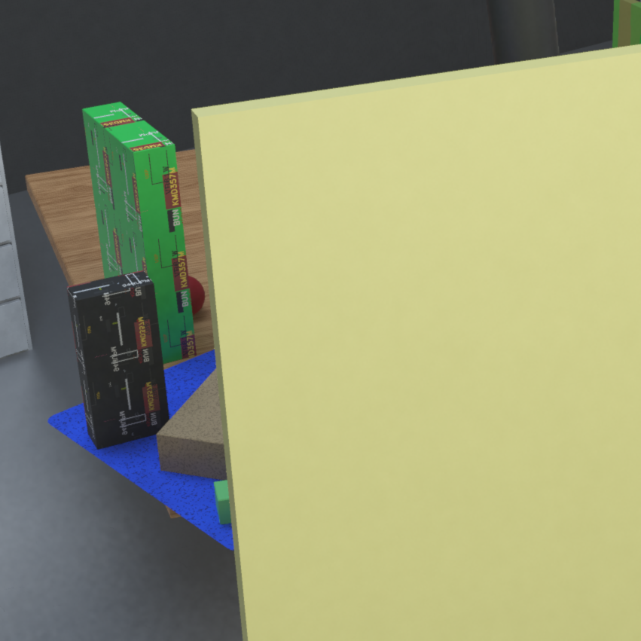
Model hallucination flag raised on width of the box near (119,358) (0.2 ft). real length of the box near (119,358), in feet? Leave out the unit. 0.6
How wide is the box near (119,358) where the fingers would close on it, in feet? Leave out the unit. 0.3
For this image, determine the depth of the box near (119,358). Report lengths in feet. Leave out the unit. 5.3
